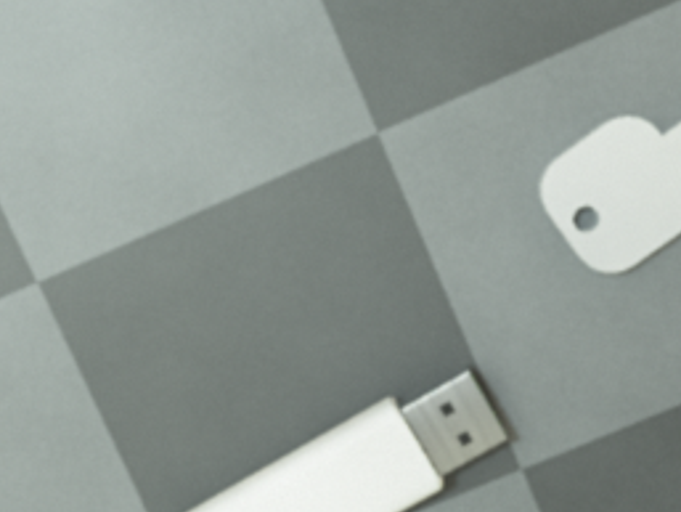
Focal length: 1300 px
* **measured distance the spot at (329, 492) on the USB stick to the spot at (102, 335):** 0.042 meters
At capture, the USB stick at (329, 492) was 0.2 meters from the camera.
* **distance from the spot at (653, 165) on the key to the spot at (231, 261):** 0.067 meters
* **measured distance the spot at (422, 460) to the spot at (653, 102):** 0.065 meters
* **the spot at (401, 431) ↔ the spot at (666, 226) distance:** 0.051 meters
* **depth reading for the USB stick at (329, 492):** 0.2 meters
